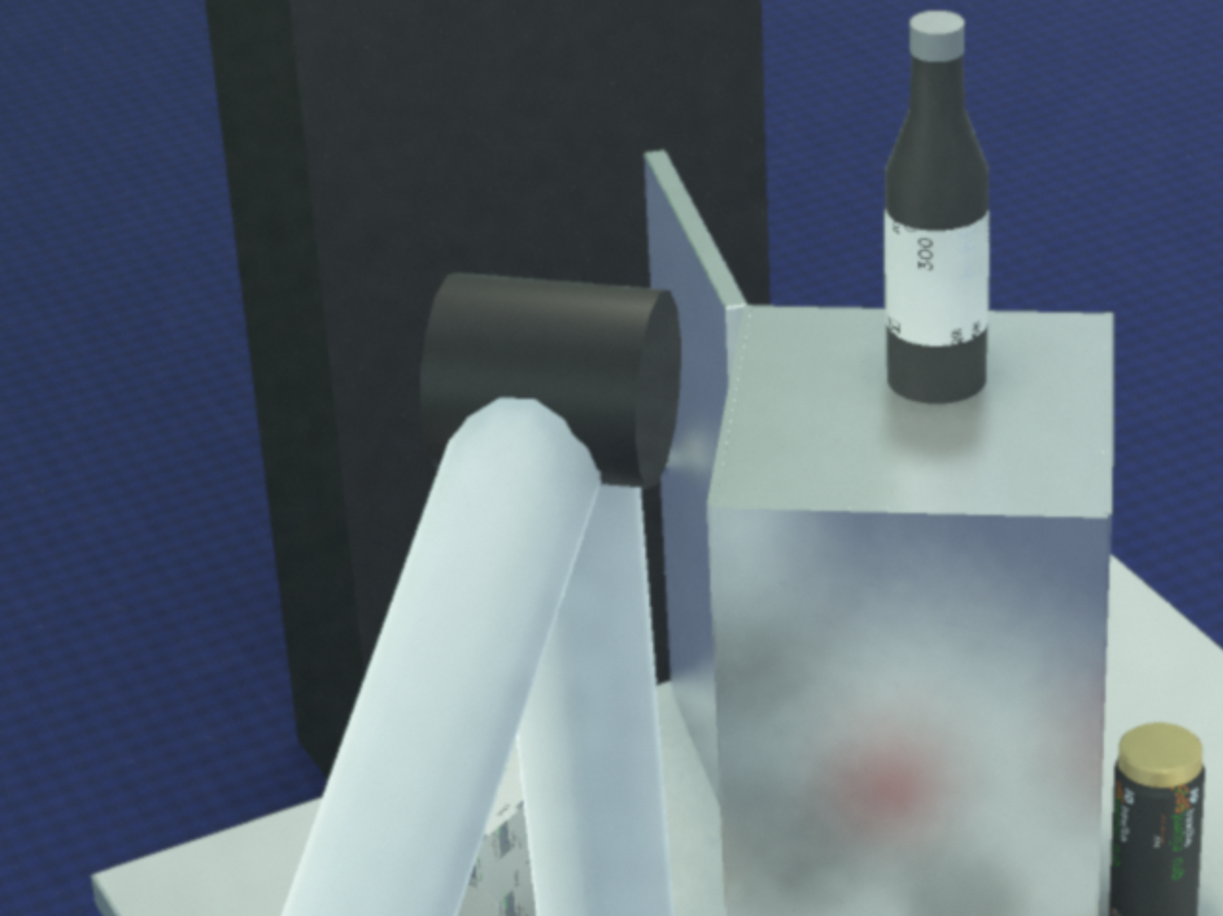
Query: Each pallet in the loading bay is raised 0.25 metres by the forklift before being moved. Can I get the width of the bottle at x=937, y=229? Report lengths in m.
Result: 0.06 metres
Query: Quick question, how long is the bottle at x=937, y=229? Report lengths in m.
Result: 0.24 metres
